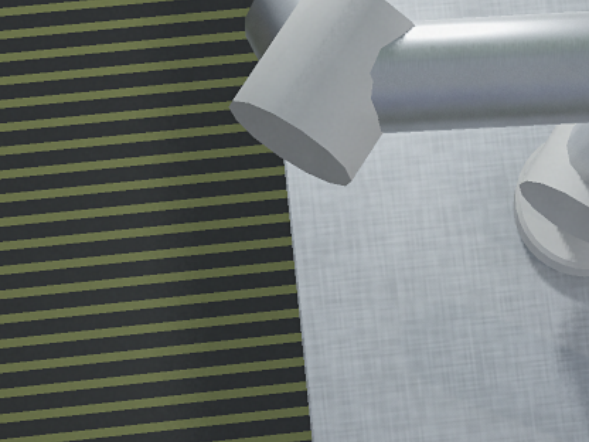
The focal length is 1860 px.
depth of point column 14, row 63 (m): 2.4
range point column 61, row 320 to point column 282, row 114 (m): 1.13
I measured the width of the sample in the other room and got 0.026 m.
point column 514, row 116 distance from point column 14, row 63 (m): 1.26
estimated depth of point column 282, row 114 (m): 1.23
